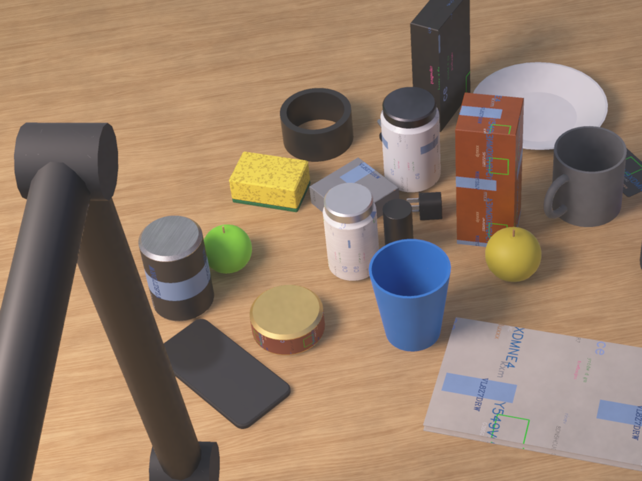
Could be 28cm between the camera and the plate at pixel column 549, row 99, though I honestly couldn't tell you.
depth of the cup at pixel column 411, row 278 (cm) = 163
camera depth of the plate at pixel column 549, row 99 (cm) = 191
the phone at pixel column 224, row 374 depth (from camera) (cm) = 161
